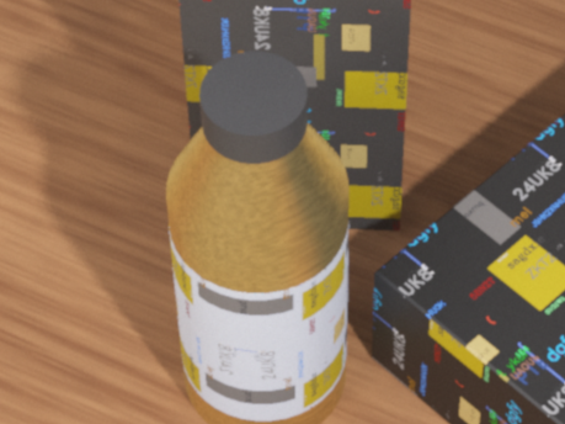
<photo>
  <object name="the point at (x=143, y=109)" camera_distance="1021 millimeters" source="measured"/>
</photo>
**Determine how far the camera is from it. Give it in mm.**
1021 millimeters

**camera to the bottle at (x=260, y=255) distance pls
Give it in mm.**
804 millimeters

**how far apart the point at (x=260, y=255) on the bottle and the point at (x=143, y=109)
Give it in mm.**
233 millimeters

